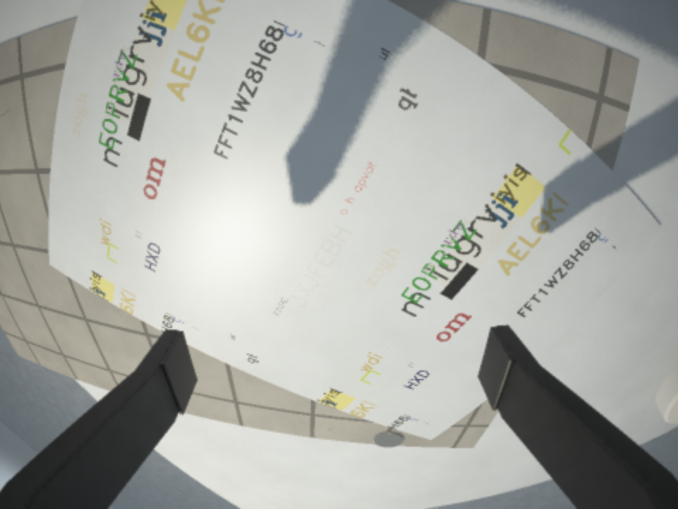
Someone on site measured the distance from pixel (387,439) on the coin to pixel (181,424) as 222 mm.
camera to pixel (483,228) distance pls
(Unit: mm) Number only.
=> 191
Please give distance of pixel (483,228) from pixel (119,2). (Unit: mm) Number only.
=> 237
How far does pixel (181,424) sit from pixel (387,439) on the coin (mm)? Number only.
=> 222
